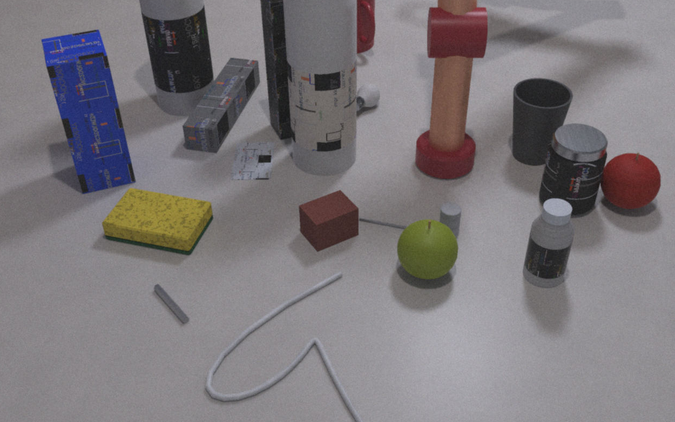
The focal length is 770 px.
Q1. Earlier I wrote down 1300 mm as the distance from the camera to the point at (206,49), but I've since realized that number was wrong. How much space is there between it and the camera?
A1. 1122 mm

